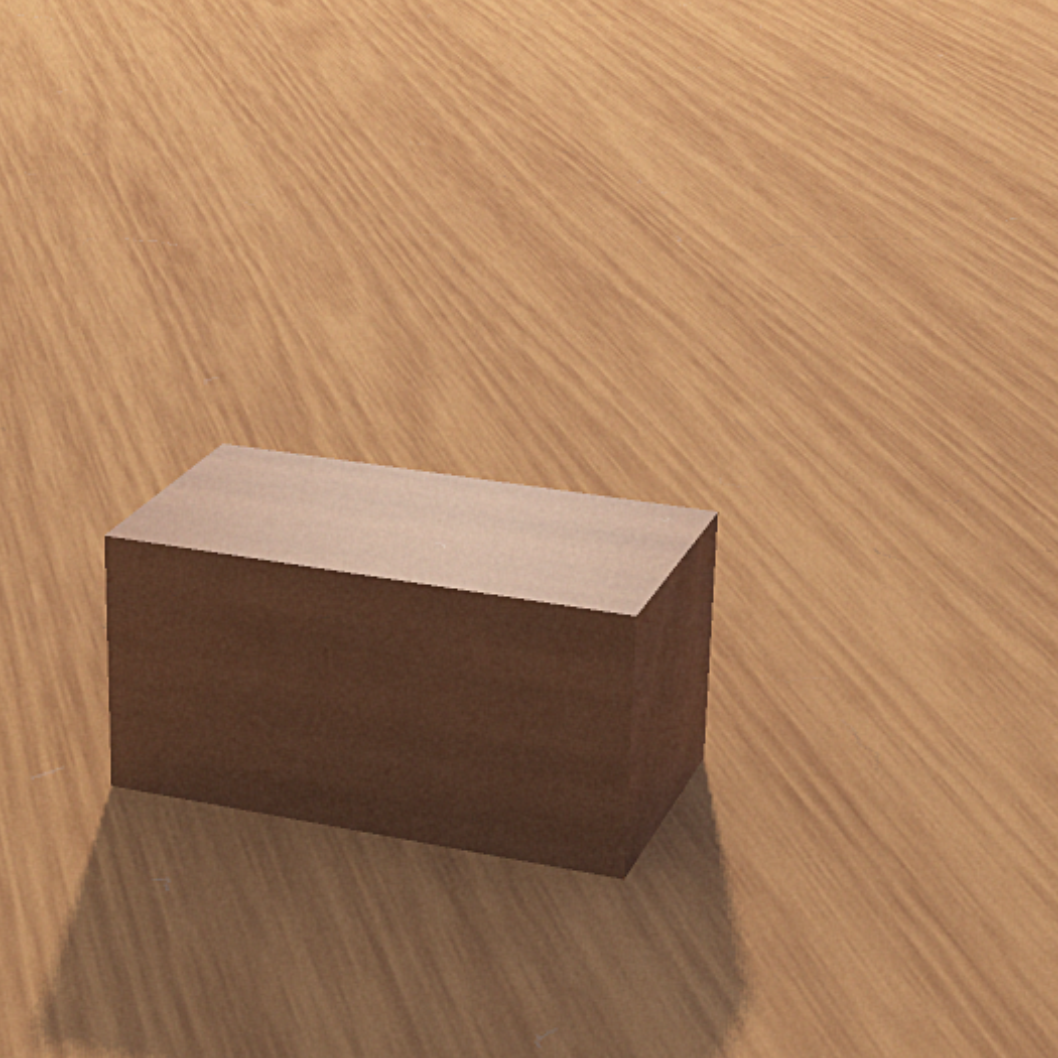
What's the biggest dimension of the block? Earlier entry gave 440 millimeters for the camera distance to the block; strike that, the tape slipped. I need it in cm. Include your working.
Depth ≈ 35.8 cm
Opposite edges: (108, 617), (705, 700)
Apparent span = √((705 − 108)² + (700 − 617)²) = 603 px
Focal length ≈ 3000 px
Real span = depth × apparent span ÷ focal length = 35.8 × 603 ÷ 3000 = 7.2 cm
